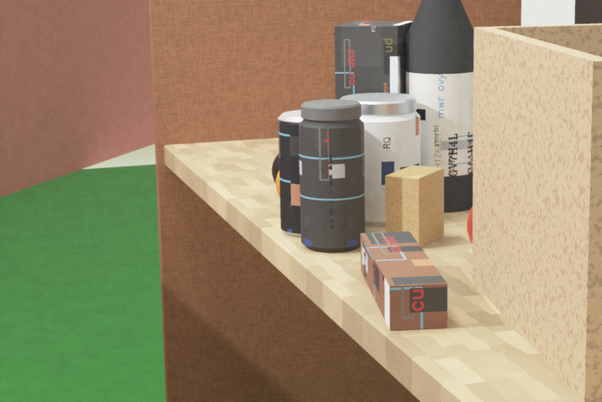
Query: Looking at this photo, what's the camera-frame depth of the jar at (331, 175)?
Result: 122.9 centimeters
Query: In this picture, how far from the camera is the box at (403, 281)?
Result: 100.5 centimeters
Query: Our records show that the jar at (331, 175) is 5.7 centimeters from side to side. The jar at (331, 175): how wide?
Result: 5.7 centimeters
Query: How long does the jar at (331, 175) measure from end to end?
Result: 13.5 centimeters
